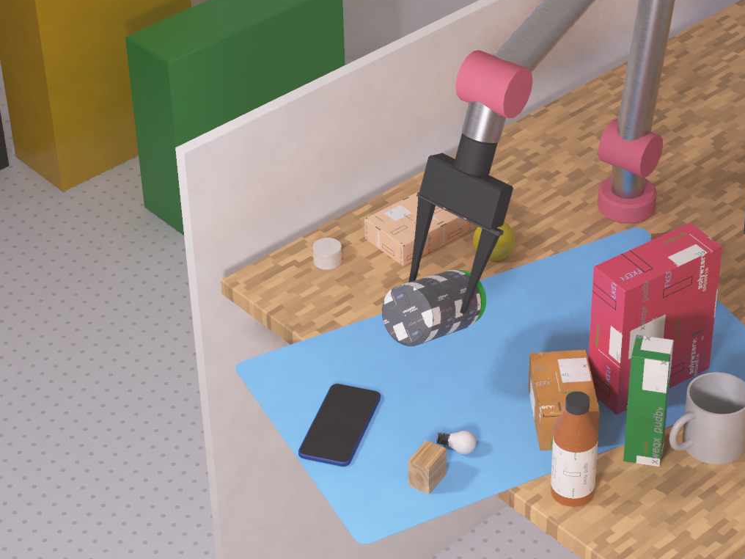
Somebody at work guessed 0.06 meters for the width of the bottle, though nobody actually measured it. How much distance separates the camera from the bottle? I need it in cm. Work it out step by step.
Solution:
Physical size ≈ 5.5 cm
Opposite edges: (553, 447), (597, 450)
Size in pixels = √((597 − 553)² + (450 − 447)²) = 44 px
Focal length ≈ 2000 px
Distance = focal length × physical size ÷ size in pixels = 2000 × 5.5 ÷ 44 = 250.0 cm
